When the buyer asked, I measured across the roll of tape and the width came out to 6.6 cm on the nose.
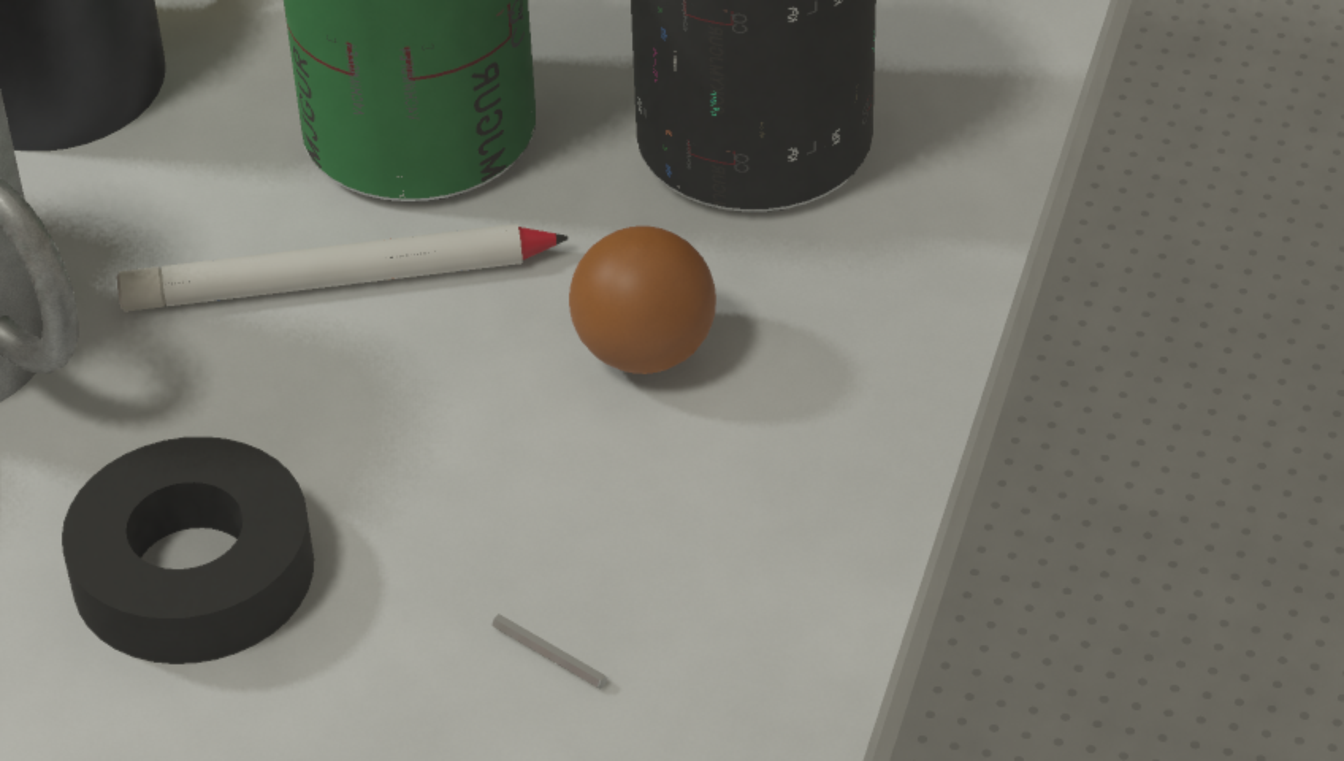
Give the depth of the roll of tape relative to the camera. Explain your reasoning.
Actual span = 6.6 cm (your figure)
Endpoints: (67, 570), (310, 530)
Span in the image = √((310 − 67)² + (570 − 530)²) = 246 px
Focal length ≈ 3310 px
Depth = focal length × actual span / span in the image = 3310 × 6.6 / 246 = 88.8 cm
